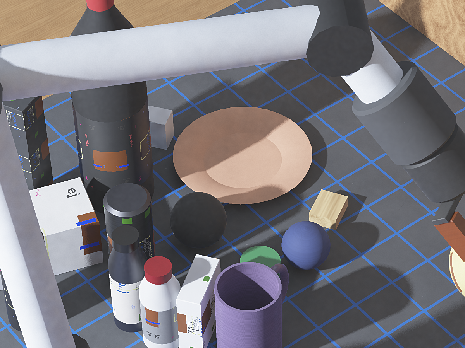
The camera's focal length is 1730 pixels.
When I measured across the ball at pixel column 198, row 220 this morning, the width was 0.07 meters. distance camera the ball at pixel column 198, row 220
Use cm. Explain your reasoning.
Real size = 7.0 cm (as stated)
Edge pixels: (170, 220), (226, 220)
Apparent size = 226 - 170 = 56 px
Distance = focal length · real size / apparent size = 1730 · 7.0 / 56 = 216.2 cm
